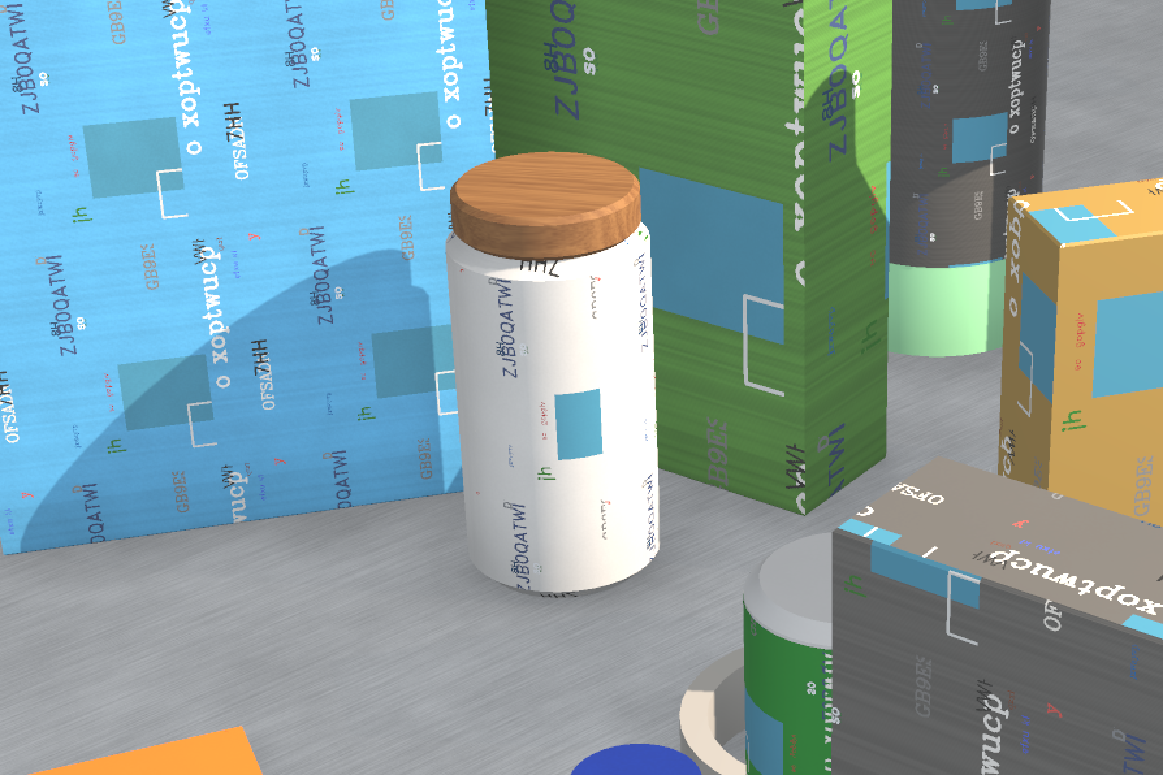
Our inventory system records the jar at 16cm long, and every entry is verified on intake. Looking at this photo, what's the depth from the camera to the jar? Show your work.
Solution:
Actual size: about 16.0 cm (as stated)
Opposite edges: (543, 152), (562, 597)
Size in the image = sqrt((562 - 543)^2 + (597 - 152)^2) = 445 px
Focal length: about 2520 px
Depth = focal length * actual size / size in the image = 2520 * 16.0 / 445 = 90.6 cm
